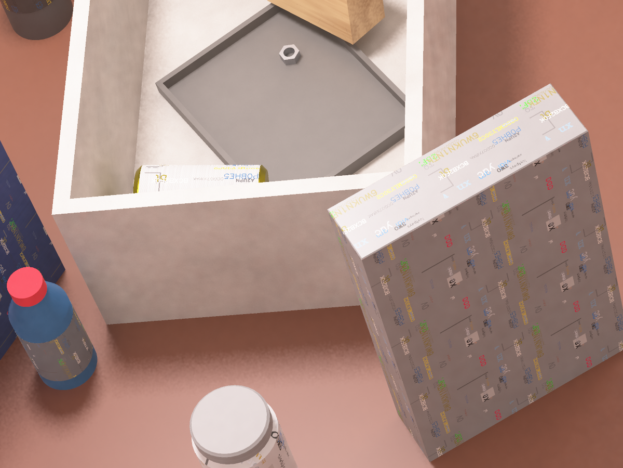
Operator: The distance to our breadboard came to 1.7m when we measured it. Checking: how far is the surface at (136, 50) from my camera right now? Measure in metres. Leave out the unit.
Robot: 2.42
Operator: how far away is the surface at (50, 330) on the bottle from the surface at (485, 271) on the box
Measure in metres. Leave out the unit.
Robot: 0.4
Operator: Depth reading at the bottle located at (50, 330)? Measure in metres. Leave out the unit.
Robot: 2.19
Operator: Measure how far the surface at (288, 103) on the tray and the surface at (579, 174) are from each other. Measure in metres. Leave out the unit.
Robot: 0.47
